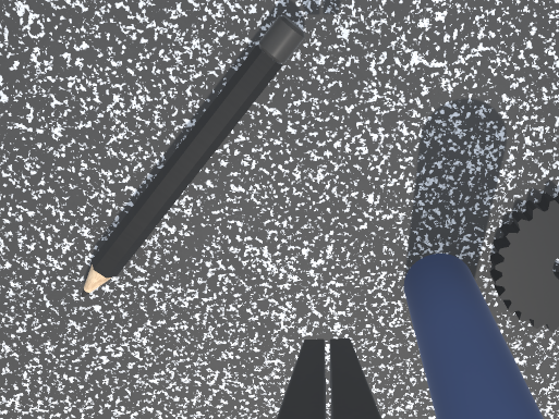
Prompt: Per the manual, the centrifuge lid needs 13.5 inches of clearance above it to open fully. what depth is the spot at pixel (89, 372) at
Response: It's roughly 8.9 inches from the lens.

